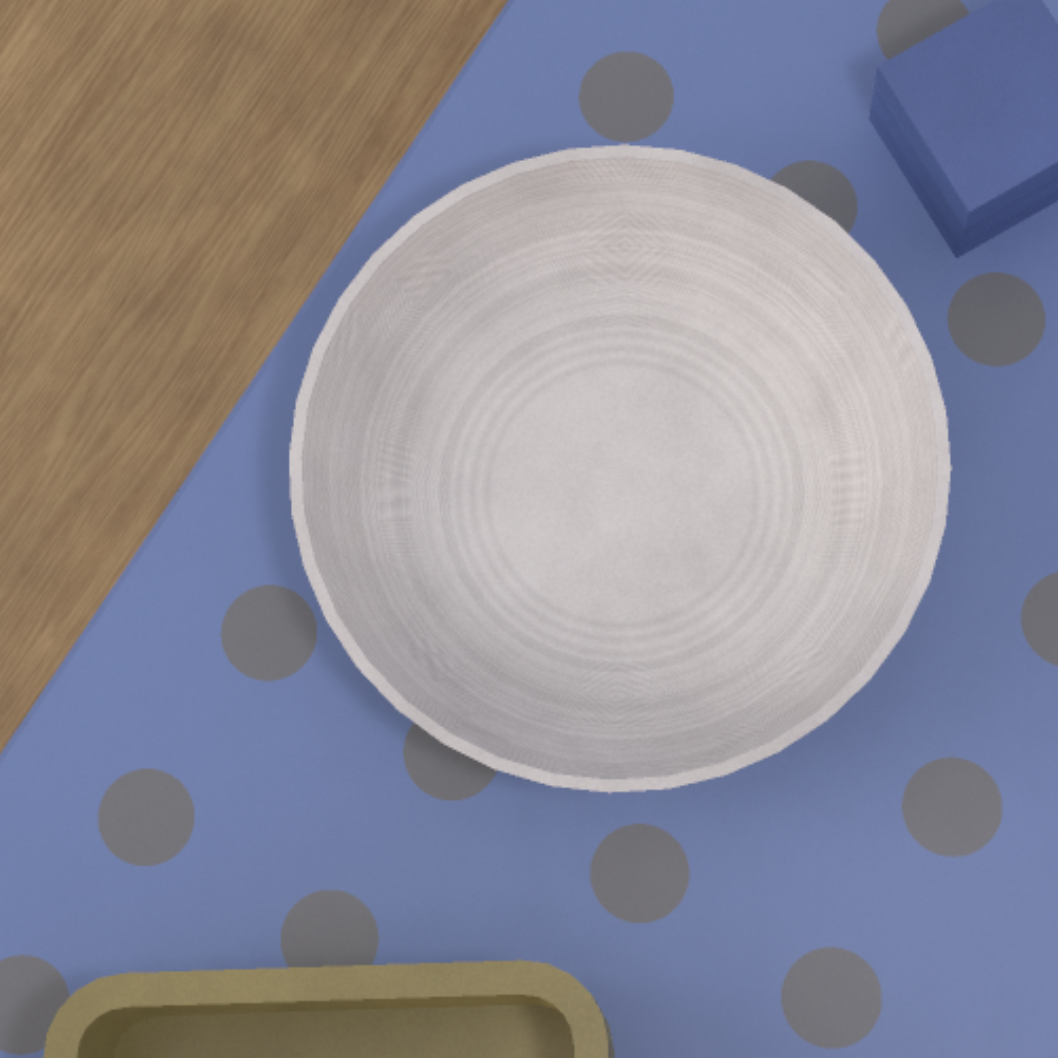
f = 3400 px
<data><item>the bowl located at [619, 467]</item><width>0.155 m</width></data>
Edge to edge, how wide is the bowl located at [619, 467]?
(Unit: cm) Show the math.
Actual size = 15.5 cm, as given
No estimate is needed, so the answer is 15.5 cm.
